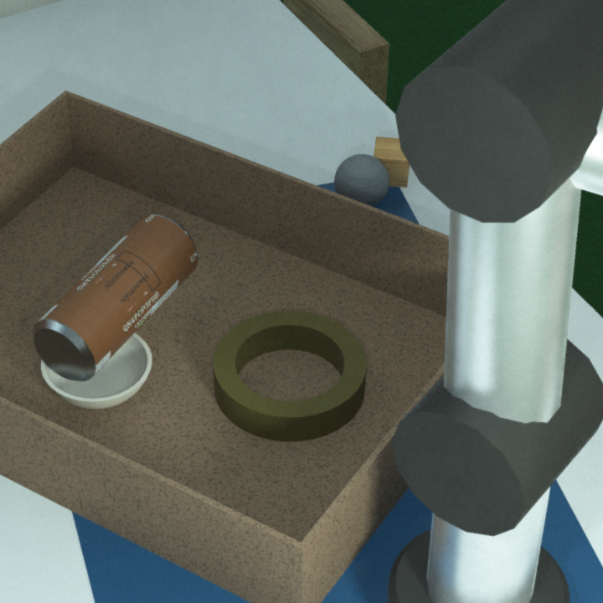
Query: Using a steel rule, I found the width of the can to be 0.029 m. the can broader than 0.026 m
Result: yes
